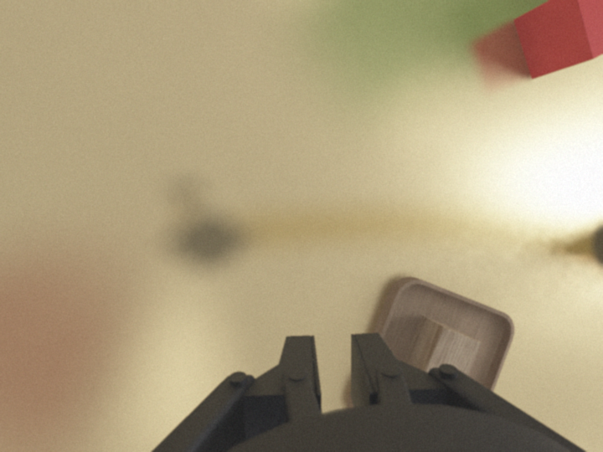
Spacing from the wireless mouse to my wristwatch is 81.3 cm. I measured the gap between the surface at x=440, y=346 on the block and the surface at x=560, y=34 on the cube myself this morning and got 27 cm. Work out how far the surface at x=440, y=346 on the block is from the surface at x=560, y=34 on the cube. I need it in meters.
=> 0.27
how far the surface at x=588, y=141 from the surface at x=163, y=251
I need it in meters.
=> 0.407
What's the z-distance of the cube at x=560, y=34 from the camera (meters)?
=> 0.305
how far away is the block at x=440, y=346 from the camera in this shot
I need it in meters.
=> 0.301
